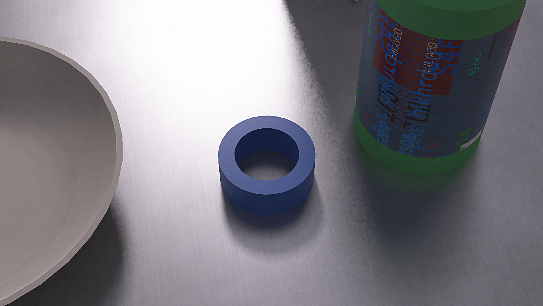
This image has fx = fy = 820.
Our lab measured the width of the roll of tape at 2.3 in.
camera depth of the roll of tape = 20.8 in.
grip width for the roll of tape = 2.3 in.
